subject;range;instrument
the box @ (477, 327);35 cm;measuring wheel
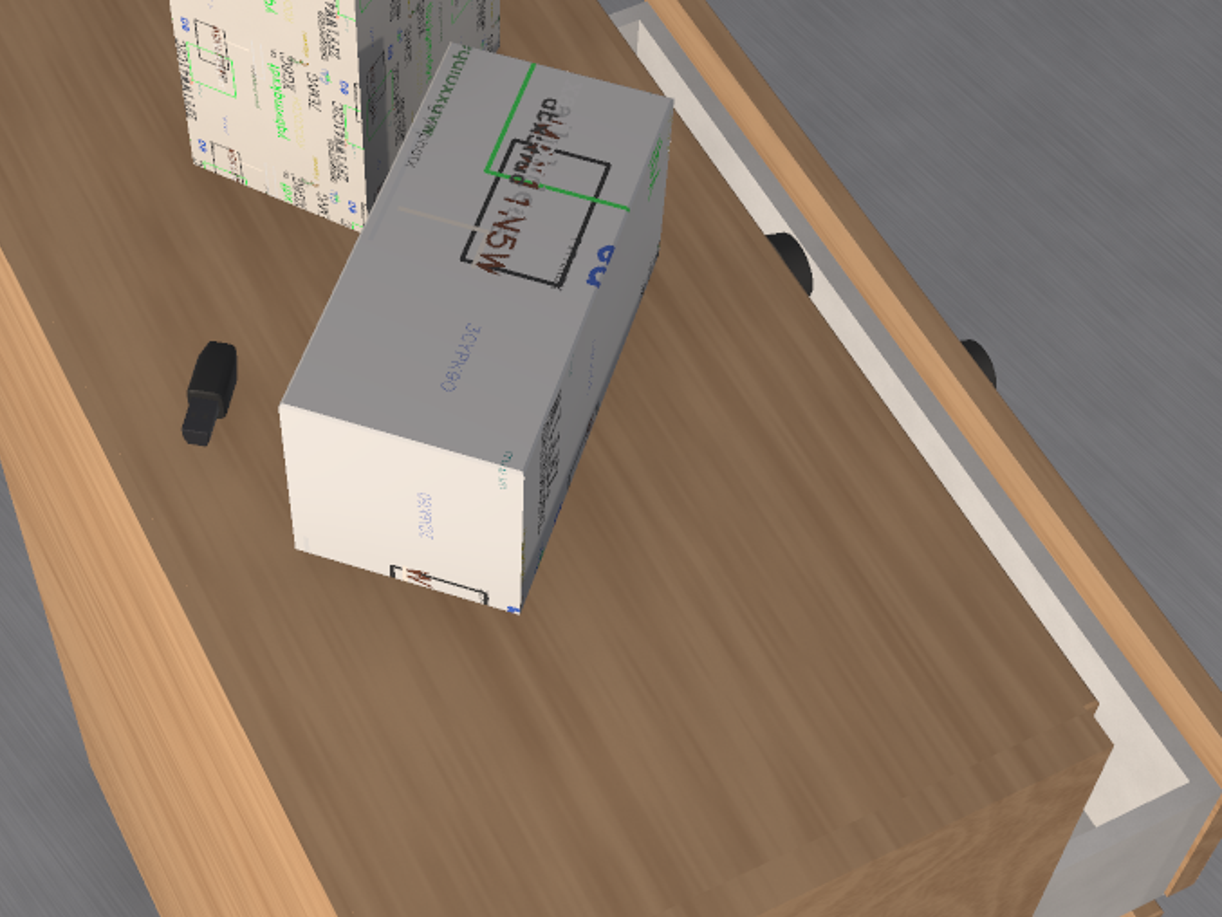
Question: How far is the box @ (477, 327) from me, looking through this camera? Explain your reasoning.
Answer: Distance: about 35.0 cm (your figure)
No estimate is needed, so the answer is 35.0 cm.
